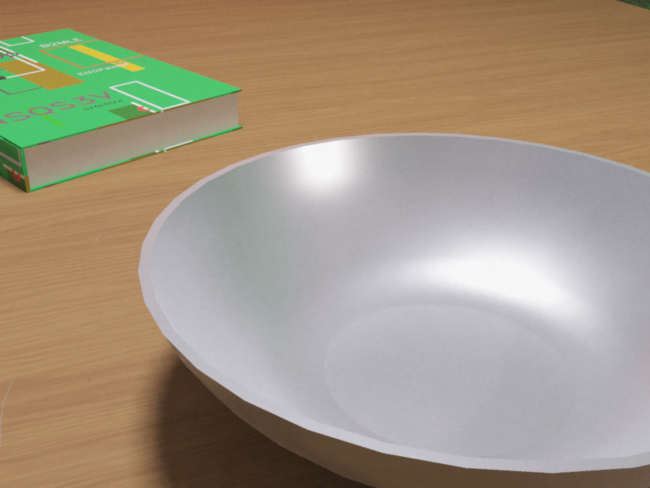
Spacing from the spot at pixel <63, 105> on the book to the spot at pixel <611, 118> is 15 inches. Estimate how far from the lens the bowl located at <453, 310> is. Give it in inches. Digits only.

13.9

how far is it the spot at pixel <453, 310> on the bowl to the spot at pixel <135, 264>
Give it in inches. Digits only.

6

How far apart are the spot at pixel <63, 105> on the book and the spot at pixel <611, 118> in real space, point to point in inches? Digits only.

15

